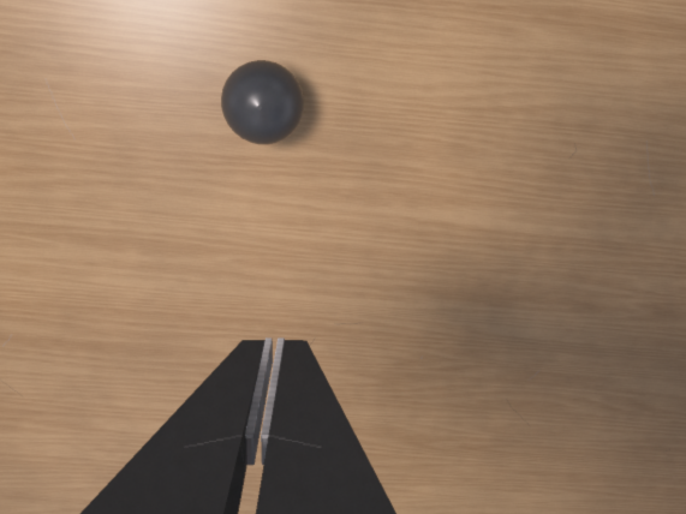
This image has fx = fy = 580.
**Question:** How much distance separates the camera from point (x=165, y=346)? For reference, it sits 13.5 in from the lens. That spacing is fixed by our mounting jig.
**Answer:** 13.5 in.

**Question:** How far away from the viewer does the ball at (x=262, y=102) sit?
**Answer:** About 10.2 in.

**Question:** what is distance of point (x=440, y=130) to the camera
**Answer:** About 12 in.

